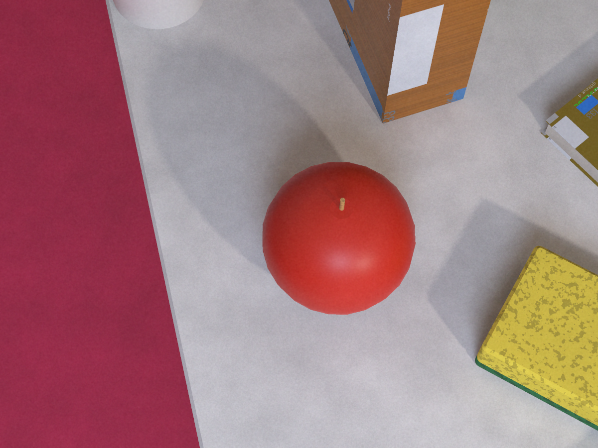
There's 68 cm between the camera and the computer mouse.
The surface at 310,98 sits 72 cm from the camera.
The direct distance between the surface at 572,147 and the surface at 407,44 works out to 13 cm.
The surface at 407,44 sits 63 cm from the camera.
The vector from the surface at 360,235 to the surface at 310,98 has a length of 15 cm.
